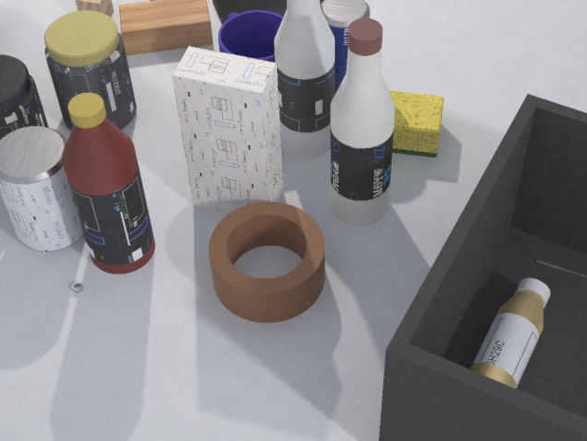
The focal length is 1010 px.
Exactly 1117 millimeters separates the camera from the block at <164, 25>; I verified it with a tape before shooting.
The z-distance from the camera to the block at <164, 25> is 1117 millimeters.
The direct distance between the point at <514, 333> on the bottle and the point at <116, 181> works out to 356 millimeters.
